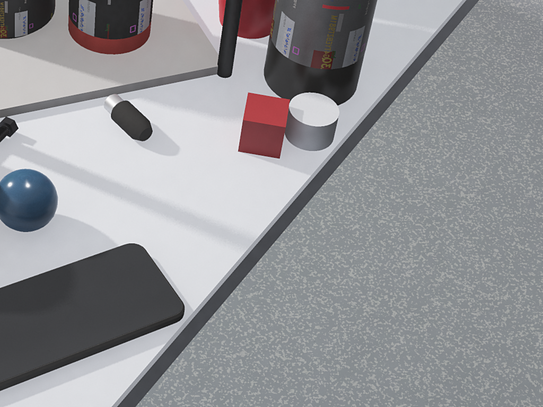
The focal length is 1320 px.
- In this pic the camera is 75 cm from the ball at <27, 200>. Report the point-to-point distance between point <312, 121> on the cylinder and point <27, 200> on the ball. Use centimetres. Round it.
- 20 cm
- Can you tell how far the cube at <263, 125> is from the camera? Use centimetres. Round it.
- That's 83 cm.
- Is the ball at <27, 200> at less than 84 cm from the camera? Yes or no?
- Yes.
